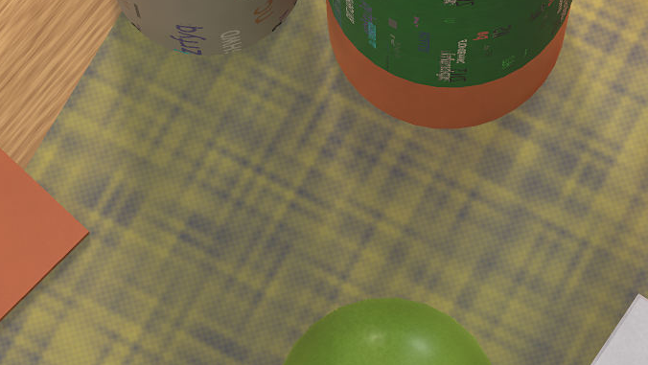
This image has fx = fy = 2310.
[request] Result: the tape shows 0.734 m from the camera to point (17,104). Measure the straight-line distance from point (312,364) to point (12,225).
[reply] 0.121 m
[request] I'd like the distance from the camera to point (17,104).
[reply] It's 0.734 m away.
